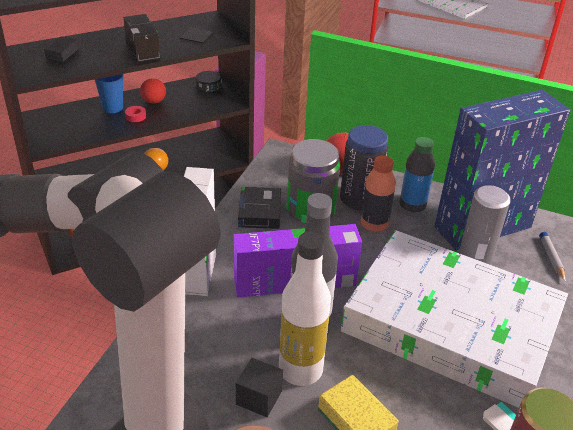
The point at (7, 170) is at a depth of 272 cm.
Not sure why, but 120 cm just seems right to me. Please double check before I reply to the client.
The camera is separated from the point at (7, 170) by 272 cm.
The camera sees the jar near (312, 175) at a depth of 115 cm.
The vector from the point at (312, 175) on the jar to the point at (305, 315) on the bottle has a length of 33 cm.
